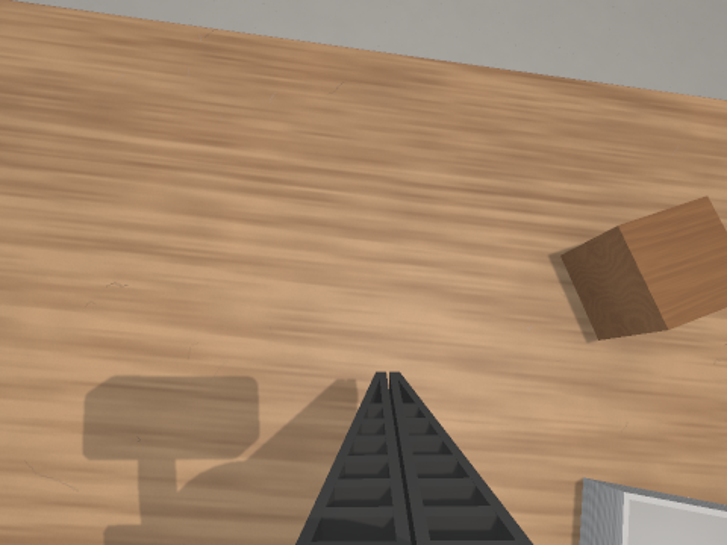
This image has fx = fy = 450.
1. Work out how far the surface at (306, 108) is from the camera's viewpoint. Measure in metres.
Looks like 0.265m.
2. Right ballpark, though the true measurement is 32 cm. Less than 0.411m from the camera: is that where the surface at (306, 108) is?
yes
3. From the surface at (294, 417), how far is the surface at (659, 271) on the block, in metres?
It comes to 0.224m.
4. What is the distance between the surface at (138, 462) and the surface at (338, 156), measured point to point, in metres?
0.227m
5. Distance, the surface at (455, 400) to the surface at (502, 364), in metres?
0.039m
